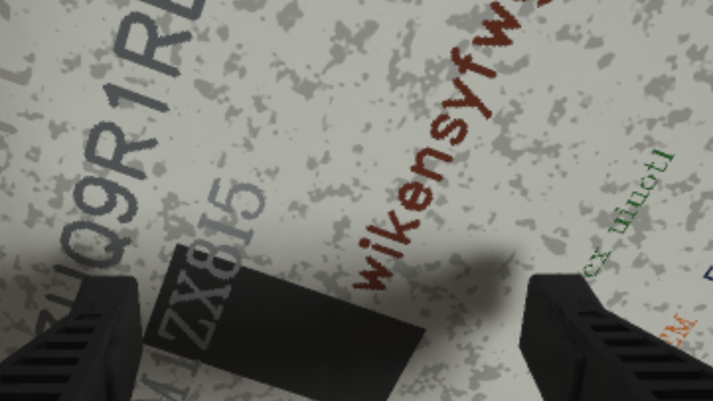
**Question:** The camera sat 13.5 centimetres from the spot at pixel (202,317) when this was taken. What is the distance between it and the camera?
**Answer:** 13.5 centimetres

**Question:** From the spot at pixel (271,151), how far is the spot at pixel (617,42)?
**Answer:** Roughly 4.9 centimetres

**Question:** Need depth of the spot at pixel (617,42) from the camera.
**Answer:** Roughly 11.8 centimetres

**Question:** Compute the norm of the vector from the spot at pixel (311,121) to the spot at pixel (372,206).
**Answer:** Roughly 1.6 centimetres

